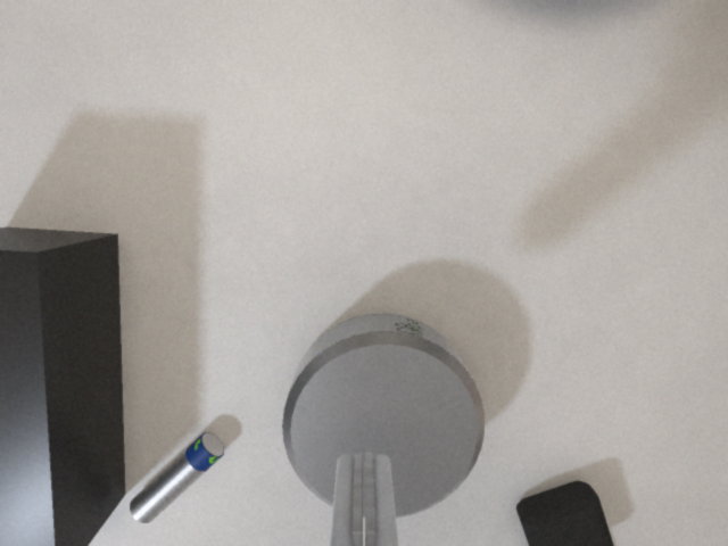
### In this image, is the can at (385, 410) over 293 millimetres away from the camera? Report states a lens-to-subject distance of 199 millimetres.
No

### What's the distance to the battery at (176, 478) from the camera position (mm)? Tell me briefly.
The depth of the battery at (176, 478) is 226 millimetres.

